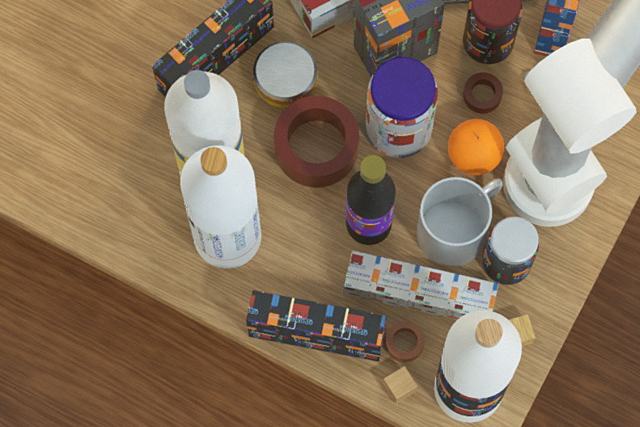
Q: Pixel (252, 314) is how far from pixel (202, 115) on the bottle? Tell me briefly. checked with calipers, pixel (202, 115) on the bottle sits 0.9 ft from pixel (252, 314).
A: Taking depth into account, pixel (202, 115) on the bottle and pixel (252, 314) are 0.9 ft apart.
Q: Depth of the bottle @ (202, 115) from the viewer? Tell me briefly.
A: In camera coordinates, the bottle @ (202, 115) has a depth of 7.2 ft.
